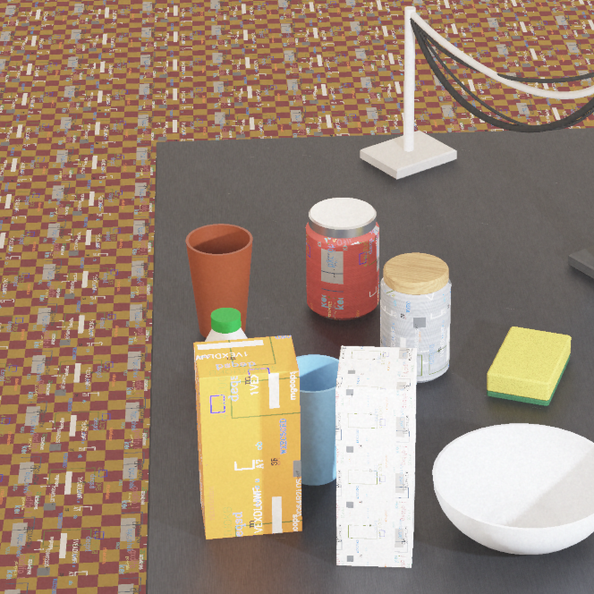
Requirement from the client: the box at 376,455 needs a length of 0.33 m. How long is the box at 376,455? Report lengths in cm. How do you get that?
Depth ≈ 191.3 cm
Opposite edges: (373, 566), (376, 347)
Size in pixels = sqrt((376 - 373)^2 + (566 - 347)^2) = 219 px
Focal length ≈ 2080 px
Real size = depth * size in pixels / focal length = 191.3 * 219 / 2080 = 20.1 cm
